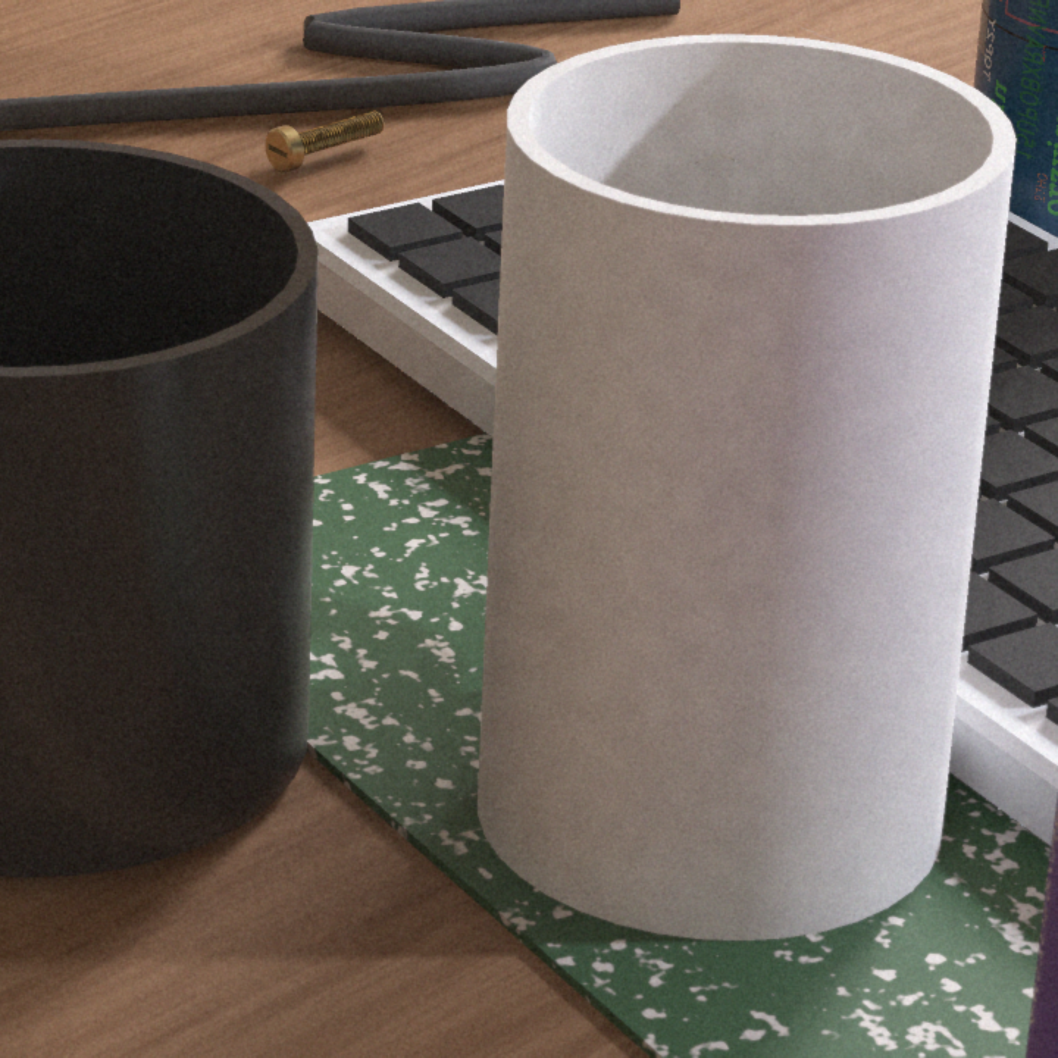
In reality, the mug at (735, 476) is 7cm wide.
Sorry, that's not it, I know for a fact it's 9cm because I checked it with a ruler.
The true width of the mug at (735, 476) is 9cm.
